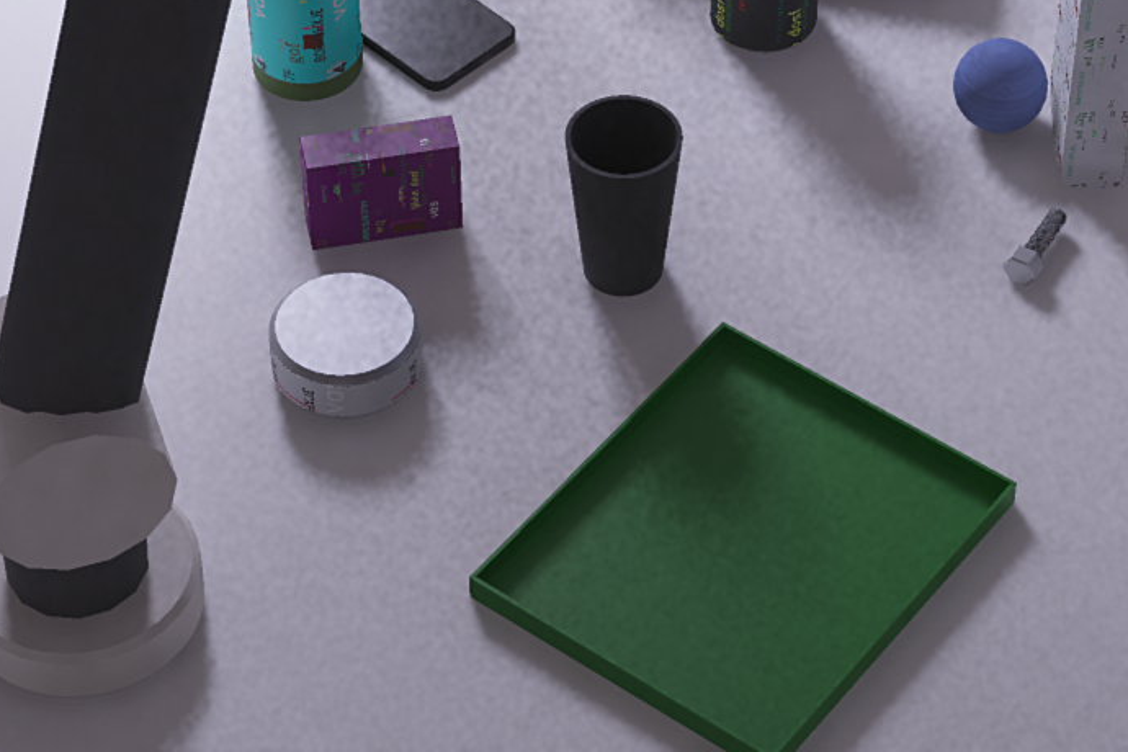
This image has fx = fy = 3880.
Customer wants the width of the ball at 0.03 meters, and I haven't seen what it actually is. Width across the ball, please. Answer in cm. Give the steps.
Depth ≈ 229.8 cm
Endpoints: (953, 85), (1047, 85)
Size in pixels = 1047 − 953 = 94 px
Real size = depth × size in pixels ÷ focal length = 229.8 × 94 ÷ 3880 = 5.6 cm
